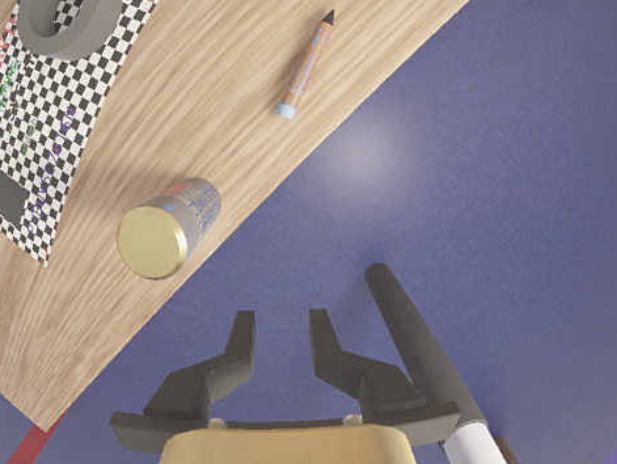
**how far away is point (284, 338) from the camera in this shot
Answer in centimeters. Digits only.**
114

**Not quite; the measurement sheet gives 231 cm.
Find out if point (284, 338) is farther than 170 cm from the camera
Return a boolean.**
true

